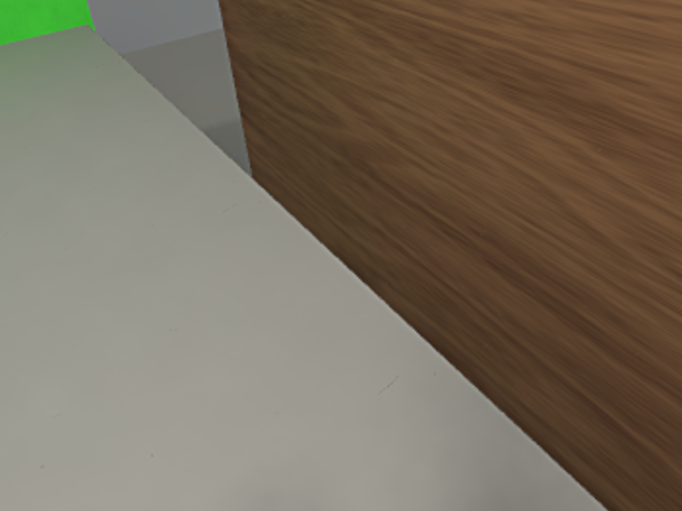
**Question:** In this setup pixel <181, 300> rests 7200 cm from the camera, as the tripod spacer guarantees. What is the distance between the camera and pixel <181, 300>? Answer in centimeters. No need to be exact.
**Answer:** About 60 cm, going by the photo. Is 7200 cm a typo?

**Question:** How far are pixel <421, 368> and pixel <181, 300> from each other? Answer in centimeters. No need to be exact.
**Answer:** 21 cm

